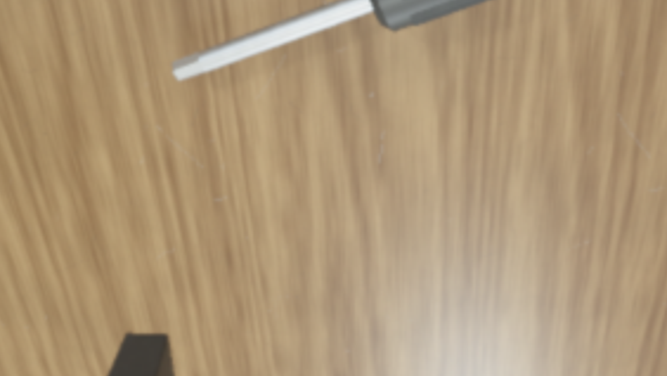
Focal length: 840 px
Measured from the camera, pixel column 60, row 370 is 38.1 cm away.
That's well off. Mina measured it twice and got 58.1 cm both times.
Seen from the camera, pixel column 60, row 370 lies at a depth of 58.1 cm.
